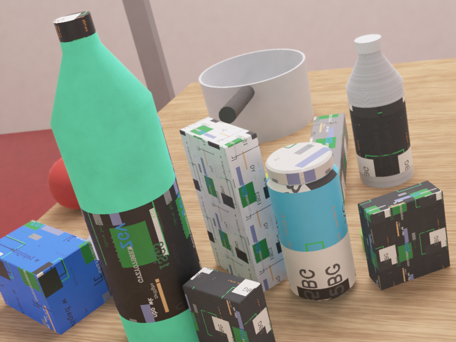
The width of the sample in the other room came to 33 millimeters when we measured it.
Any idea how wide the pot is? 160 millimeters
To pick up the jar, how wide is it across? 65 millimeters
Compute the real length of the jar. 150 millimeters
